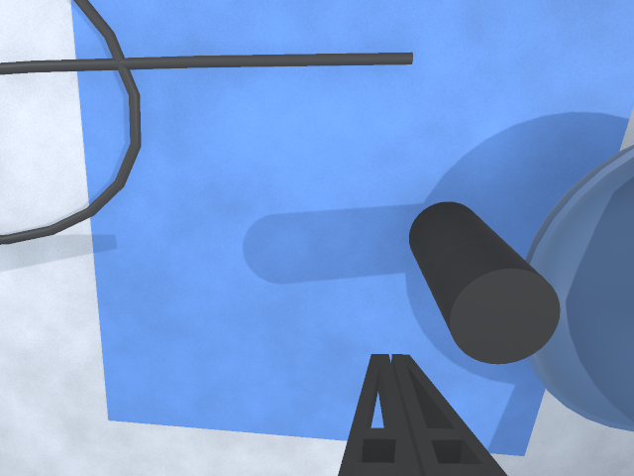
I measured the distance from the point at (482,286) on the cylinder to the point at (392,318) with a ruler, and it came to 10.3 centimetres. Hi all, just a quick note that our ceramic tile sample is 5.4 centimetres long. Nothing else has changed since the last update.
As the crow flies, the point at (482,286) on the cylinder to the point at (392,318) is 10.3 centimetres.
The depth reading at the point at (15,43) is 20.4 centimetres.
